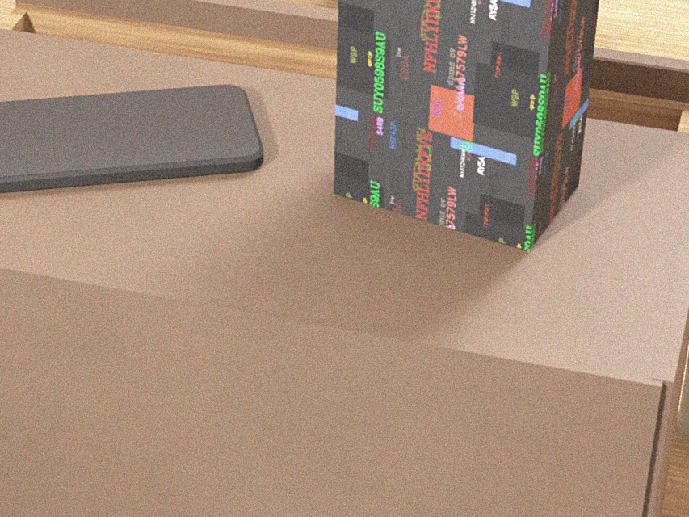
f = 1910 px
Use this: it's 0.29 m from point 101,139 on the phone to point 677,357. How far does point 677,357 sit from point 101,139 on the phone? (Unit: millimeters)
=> 290 mm
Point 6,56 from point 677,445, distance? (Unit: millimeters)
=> Roughly 439 mm
